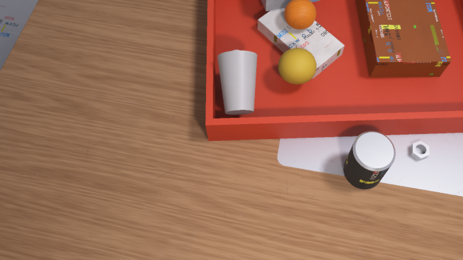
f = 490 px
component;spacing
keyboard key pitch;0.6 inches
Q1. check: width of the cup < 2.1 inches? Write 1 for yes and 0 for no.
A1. 0

